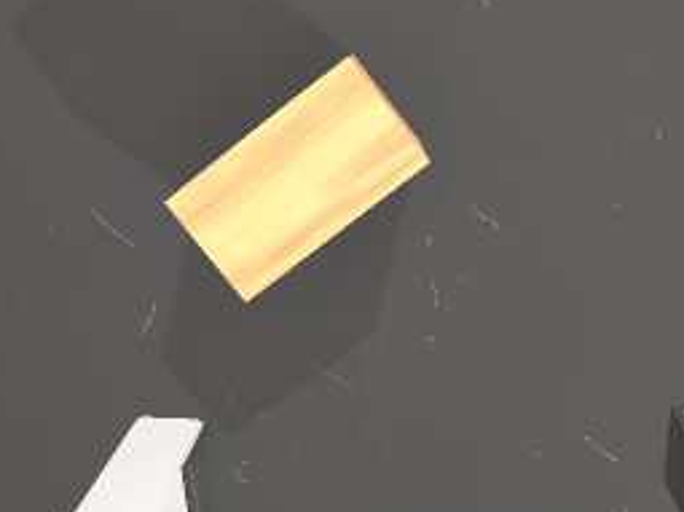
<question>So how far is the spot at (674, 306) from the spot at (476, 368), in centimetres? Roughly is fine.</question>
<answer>8</answer>
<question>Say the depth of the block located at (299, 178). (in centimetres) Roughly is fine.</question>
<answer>25</answer>
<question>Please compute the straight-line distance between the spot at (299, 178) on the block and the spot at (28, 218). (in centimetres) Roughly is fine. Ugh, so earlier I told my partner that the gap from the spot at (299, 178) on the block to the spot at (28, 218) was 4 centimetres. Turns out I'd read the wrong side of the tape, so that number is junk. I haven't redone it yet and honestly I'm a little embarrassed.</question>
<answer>13</answer>
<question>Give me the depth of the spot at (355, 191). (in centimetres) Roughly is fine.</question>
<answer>25</answer>
